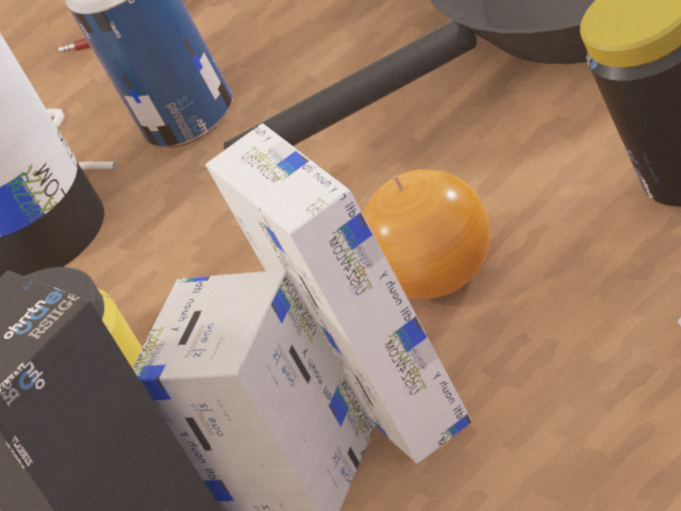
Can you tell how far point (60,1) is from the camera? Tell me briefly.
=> Along the camera's viewing axis, point (60,1) is 1.91 m out.
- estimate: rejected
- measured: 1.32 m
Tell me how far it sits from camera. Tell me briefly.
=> The z-distance from the camera to point (60,1) is 1.32 m.
